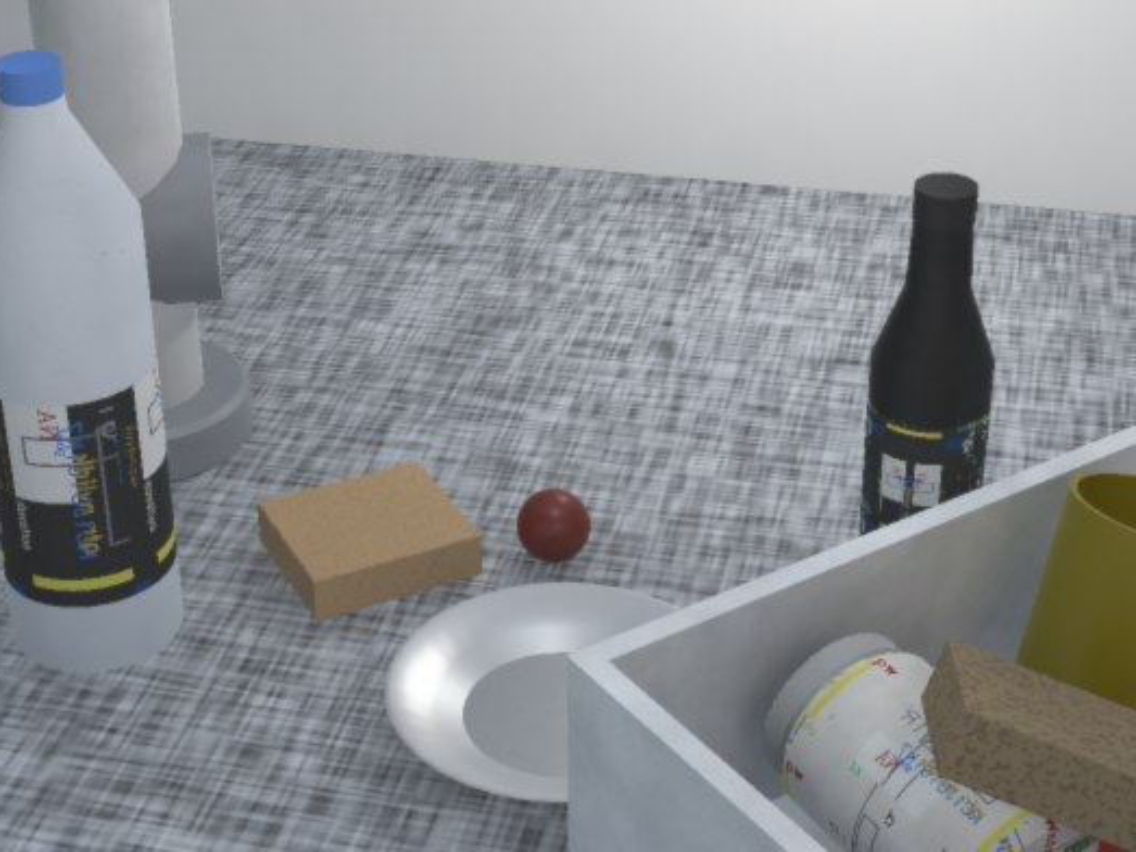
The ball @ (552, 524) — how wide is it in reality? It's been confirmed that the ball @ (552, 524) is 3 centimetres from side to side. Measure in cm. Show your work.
Physical span ≈ 3.0 cm, as given
Answer: 3.0 cm
